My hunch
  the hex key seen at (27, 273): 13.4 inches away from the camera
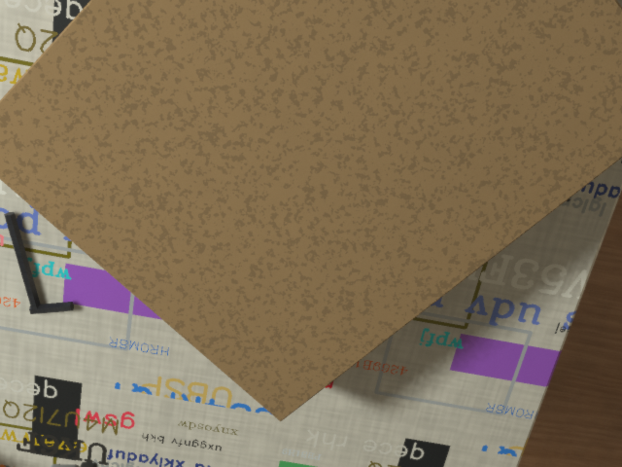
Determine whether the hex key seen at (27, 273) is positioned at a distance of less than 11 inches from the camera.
nope
